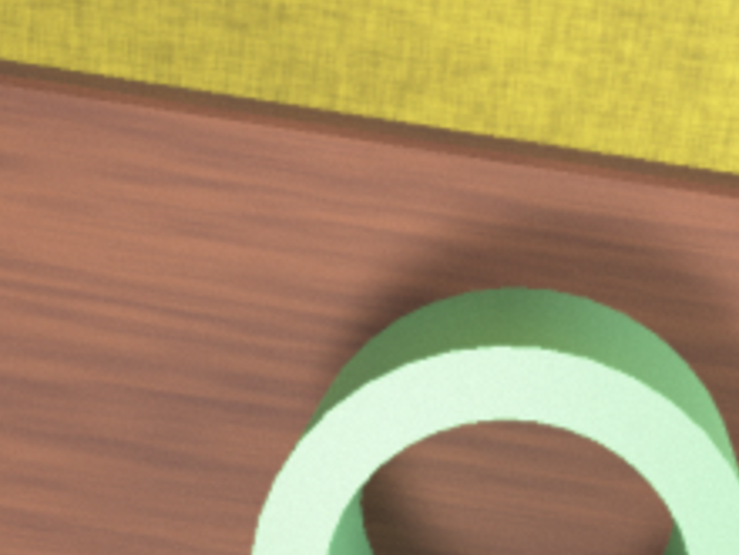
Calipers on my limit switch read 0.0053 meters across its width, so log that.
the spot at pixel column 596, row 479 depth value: 0.312 meters
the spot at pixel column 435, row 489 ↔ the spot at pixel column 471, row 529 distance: 0.014 meters
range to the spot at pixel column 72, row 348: 0.324 meters
